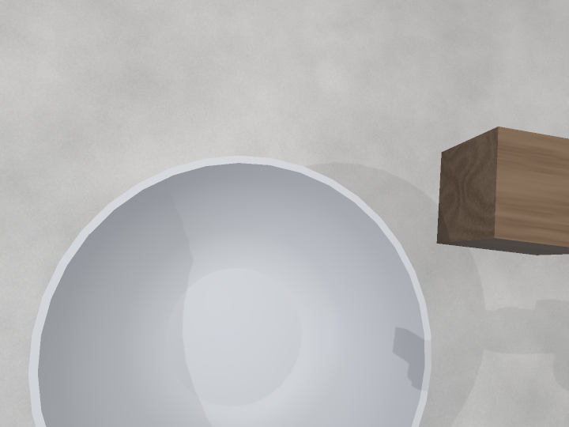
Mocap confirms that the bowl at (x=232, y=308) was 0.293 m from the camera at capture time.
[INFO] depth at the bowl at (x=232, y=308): 0.293 m
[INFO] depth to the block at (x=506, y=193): 0.275 m
